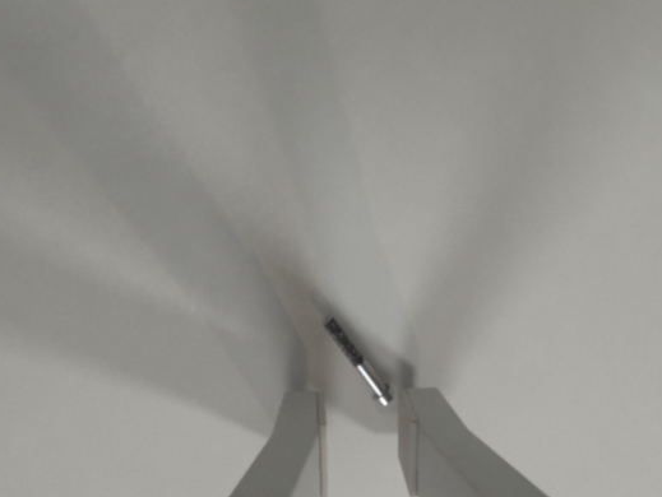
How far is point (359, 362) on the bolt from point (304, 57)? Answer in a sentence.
I get 8.6 cm.
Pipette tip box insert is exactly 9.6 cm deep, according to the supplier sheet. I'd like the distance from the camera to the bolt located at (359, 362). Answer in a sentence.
I'd say 14.3 cm.
